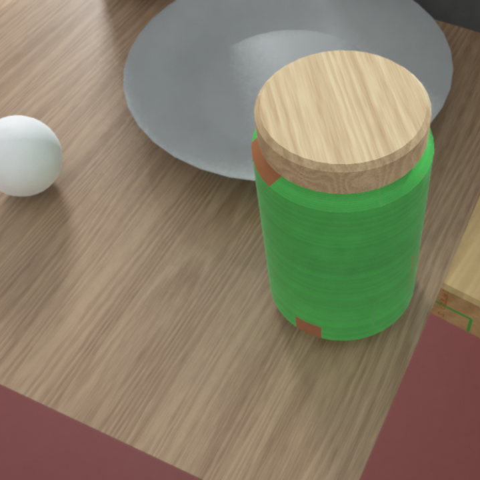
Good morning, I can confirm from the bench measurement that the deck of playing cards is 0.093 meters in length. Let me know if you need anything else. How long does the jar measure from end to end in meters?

0.128

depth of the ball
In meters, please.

0.368

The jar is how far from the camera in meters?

0.253

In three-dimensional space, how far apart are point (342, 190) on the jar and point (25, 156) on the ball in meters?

0.196

